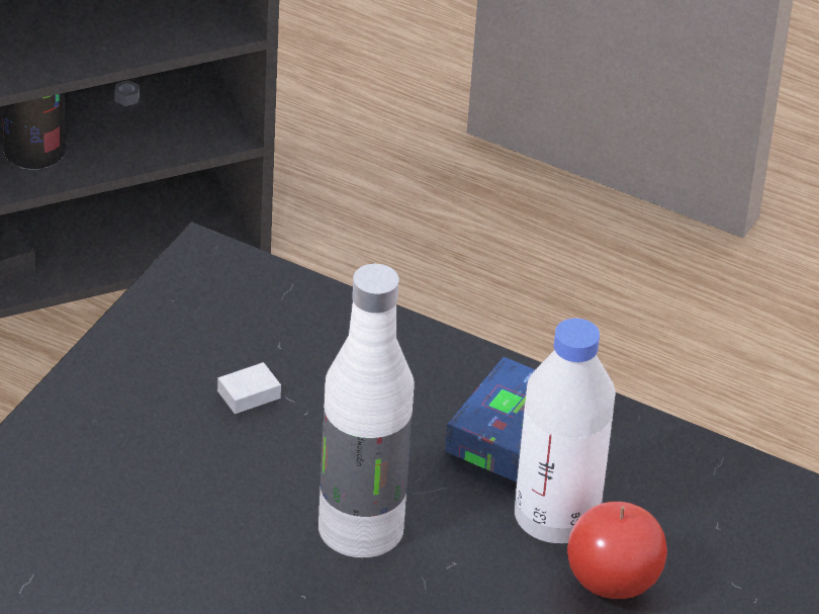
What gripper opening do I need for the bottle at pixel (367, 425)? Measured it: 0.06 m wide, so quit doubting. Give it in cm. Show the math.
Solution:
Actual size ≈ 6.0 cm (from the question)
No estimate is needed, so the answer is 6.0 cm.
